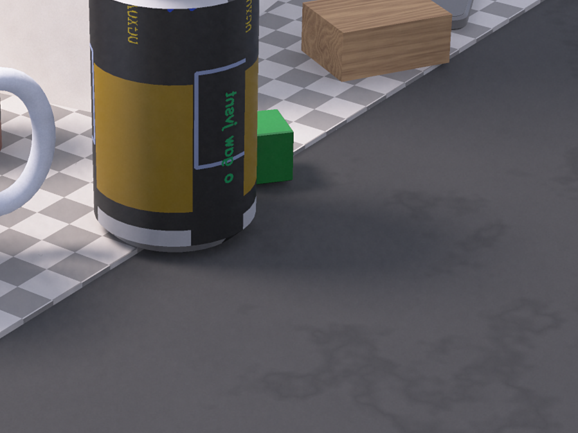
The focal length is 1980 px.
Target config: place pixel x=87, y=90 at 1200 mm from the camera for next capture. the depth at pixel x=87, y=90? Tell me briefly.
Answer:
The distance from the camera to pixel x=87, y=90 is 989 mm.
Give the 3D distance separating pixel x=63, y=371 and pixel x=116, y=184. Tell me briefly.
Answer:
Going straight from pixel x=63, y=371 to pixel x=116, y=184 covers 105 mm.
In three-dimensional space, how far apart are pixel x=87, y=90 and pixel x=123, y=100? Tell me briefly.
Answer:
Pixel x=87, y=90 and pixel x=123, y=100 are 161 mm apart.
